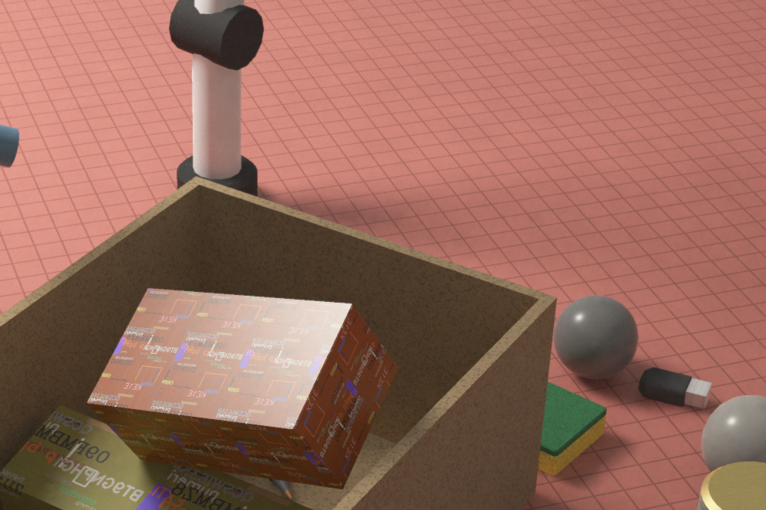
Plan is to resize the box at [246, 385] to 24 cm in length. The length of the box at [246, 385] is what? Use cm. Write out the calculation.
Depth: about 121.8 cm
Opposite edges: (109, 361), (382, 401)
Size in the image = sqrt((382 - 109)^2 + (401 - 361)^2) = 276 px
Focal length: about 1910 px
Actual size = depth * size in the image / focal length = 121.8 * 276 / 1910 = 17.6 cm
